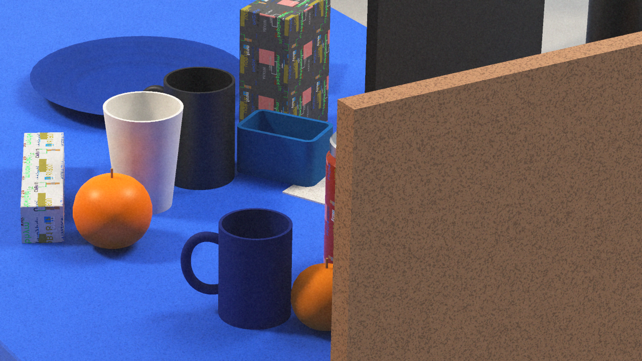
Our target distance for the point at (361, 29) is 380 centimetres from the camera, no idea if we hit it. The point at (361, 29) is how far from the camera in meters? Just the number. 2.86
